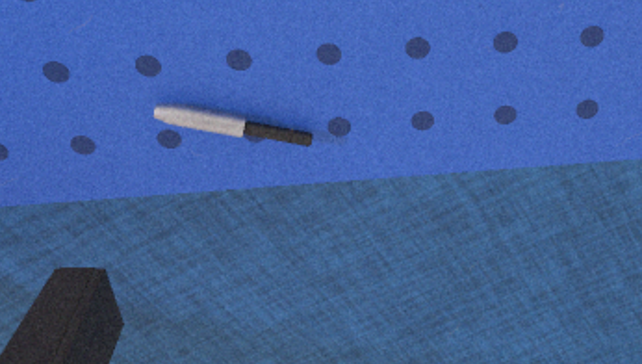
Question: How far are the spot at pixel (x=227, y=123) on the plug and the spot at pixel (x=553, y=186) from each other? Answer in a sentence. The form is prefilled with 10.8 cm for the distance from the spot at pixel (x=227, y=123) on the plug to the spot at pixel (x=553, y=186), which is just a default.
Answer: The distance from the spot at pixel (x=227, y=123) on the plug to the spot at pixel (x=553, y=186) is 15.8 cm.

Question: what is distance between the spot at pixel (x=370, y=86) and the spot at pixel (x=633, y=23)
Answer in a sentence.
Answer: A straight line from the spot at pixel (x=370, y=86) to the spot at pixel (x=633, y=23) would be 11.8 cm long.

